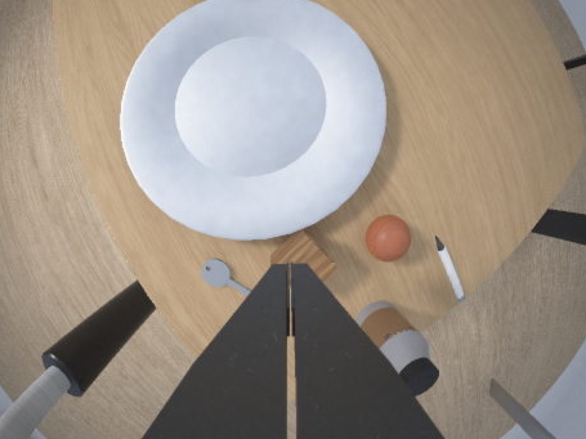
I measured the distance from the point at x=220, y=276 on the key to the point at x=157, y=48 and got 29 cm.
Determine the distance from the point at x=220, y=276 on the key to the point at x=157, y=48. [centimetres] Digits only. 29
